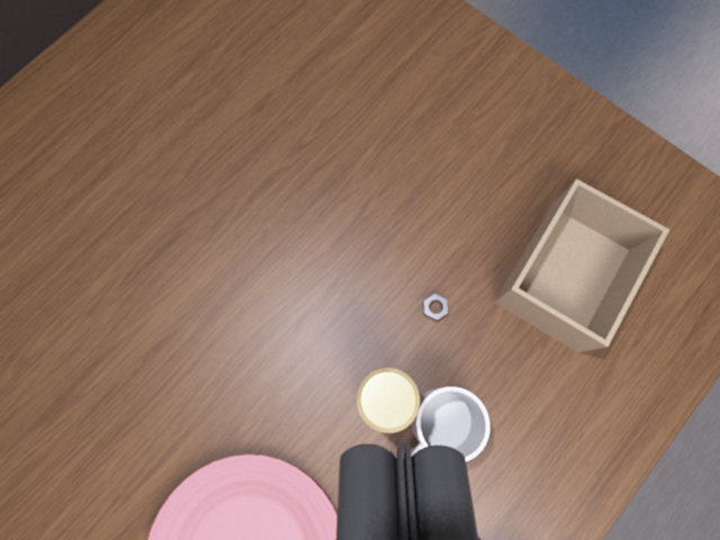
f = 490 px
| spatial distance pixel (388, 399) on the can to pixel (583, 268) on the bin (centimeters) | 30.3 |
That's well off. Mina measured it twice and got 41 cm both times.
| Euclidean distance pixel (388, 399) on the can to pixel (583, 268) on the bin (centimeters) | 41 |
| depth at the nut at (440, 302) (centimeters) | 74.8 |
